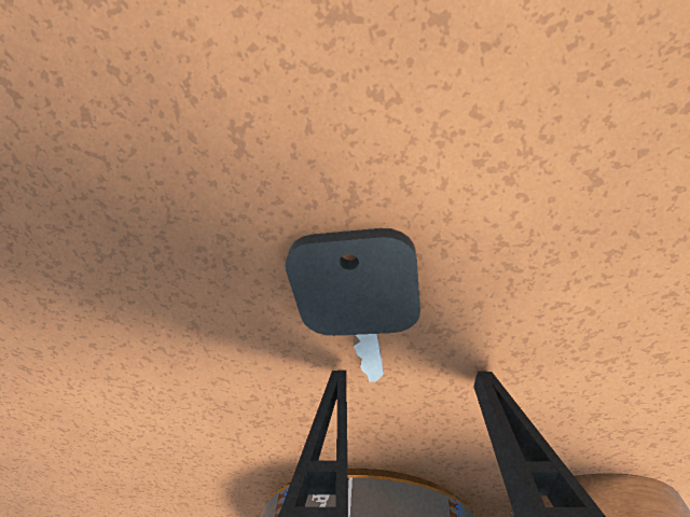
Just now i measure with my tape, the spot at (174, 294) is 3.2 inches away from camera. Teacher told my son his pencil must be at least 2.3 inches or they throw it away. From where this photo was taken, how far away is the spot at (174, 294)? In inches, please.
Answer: 3.2 inches
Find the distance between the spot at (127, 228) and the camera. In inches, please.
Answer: 2.8 inches
